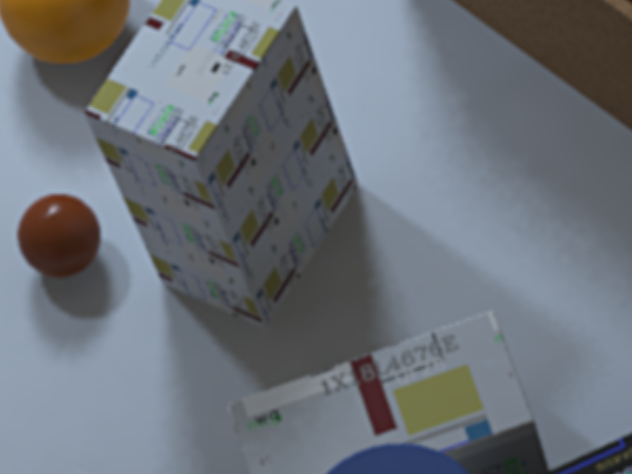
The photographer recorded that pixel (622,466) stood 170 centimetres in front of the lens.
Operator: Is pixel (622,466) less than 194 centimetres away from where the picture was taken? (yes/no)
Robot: yes
